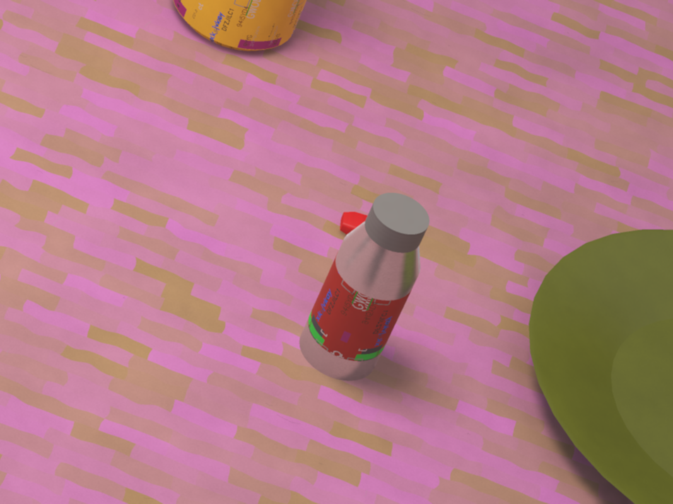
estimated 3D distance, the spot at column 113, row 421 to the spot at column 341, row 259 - 0.14 m
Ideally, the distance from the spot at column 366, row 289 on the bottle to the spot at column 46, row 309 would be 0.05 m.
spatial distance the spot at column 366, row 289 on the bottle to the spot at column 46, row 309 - 0.16 m
